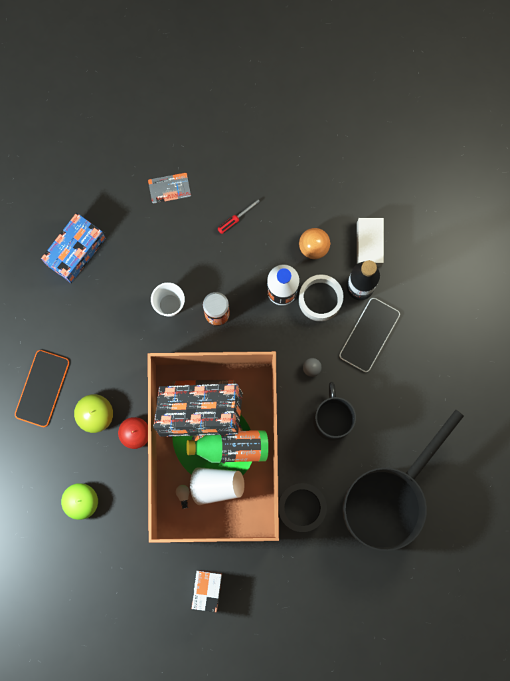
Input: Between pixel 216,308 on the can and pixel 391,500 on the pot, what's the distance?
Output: 55 centimeters
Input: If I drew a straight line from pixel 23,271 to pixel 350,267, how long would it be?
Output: 71 centimeters
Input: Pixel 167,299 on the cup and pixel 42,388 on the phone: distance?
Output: 33 centimeters
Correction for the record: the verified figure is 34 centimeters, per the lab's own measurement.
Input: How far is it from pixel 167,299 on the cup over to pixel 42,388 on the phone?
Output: 34 centimeters
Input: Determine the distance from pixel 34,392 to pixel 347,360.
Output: 70 centimeters
